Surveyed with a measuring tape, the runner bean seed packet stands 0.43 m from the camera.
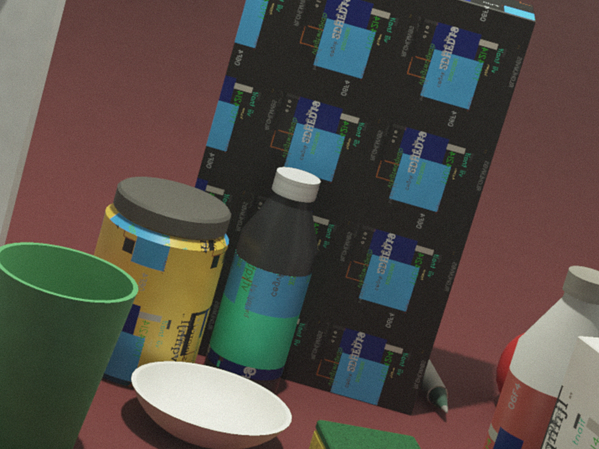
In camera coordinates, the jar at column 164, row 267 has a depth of 1.46 m.
